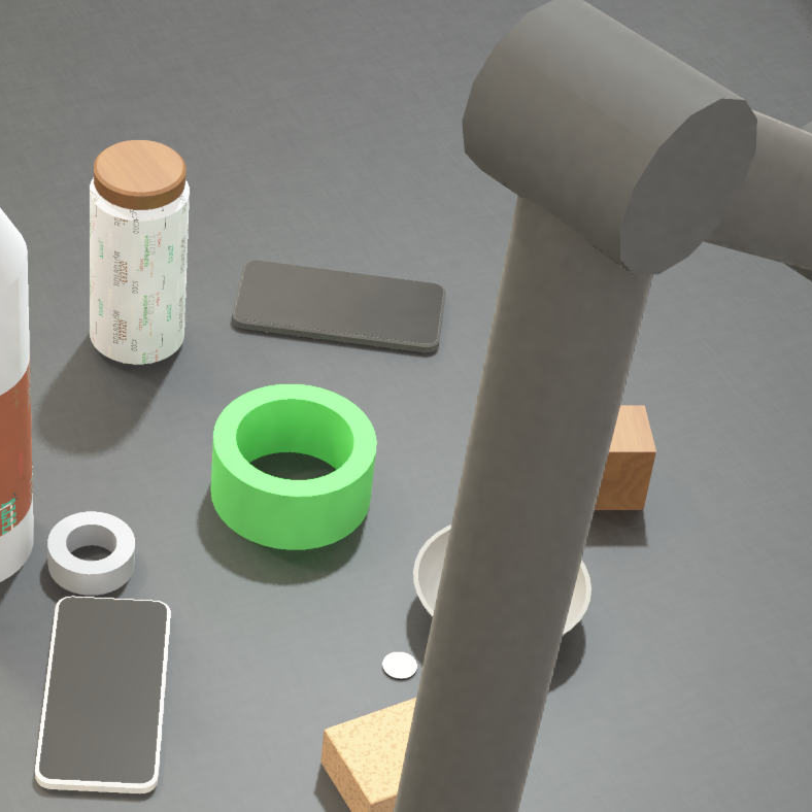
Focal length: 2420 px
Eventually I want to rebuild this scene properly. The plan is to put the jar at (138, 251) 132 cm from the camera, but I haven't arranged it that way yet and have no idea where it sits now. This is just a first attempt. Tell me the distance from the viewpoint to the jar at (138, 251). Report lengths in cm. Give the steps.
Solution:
Actual span ≈ 15.7 cm
Opposite edges: (139, 140), (139, 364)
Span in the image = 364 - 140 = 224 px
Depth = focal length · actual span / span in the image = 2420 · 15.7 / 224 = 169.6 cm
